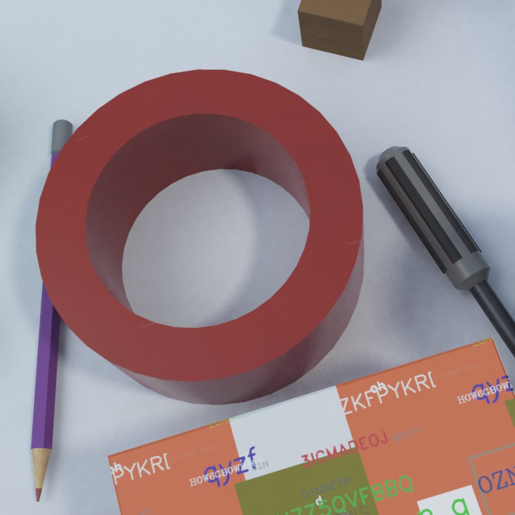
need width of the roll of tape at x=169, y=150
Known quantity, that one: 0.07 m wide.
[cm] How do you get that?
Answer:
True span ≈ 7.0 cm (your figure)
No estimate is needed, so the answer is 7.0 cm.
